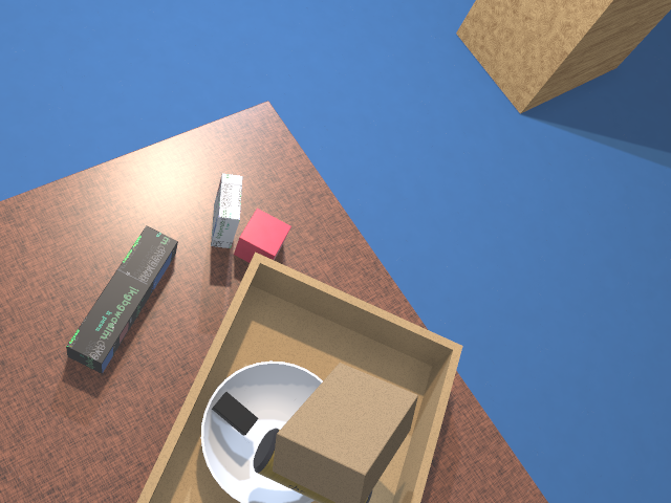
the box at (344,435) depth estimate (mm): 779
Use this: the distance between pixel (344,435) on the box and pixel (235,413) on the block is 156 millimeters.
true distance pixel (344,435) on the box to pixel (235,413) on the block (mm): 156
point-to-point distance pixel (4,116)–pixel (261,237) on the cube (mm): 1395
